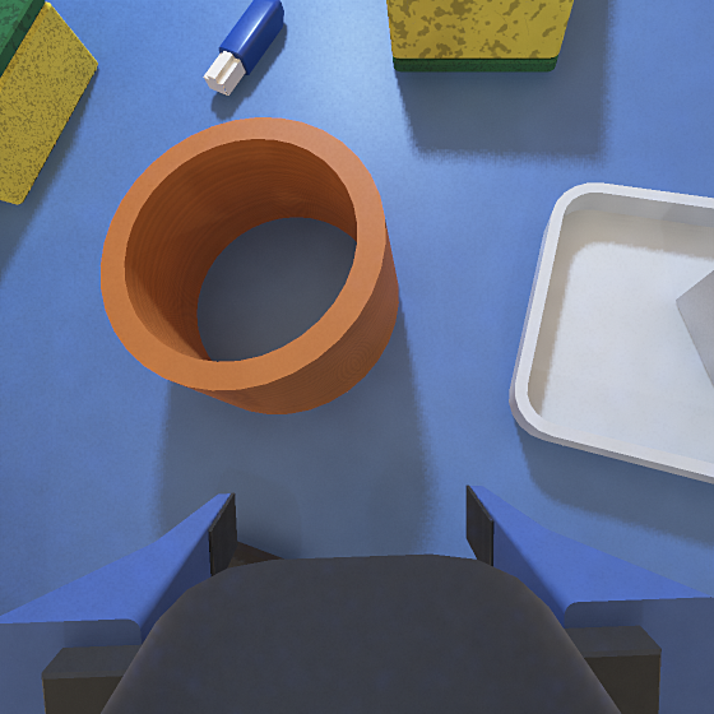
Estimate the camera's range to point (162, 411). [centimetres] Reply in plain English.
The depth of point (162, 411) is 18.9 cm.
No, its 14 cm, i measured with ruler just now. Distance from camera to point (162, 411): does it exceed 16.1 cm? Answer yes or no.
No
